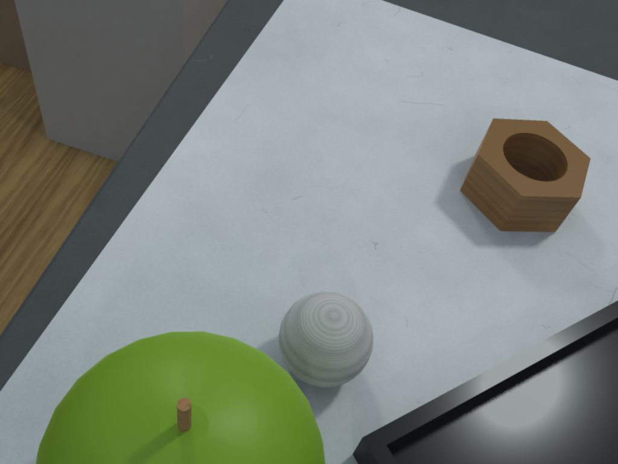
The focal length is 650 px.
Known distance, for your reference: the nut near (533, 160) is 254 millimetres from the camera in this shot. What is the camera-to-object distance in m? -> 0.254 m
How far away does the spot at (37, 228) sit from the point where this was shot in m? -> 1.312 m
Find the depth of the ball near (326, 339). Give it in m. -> 0.174 m
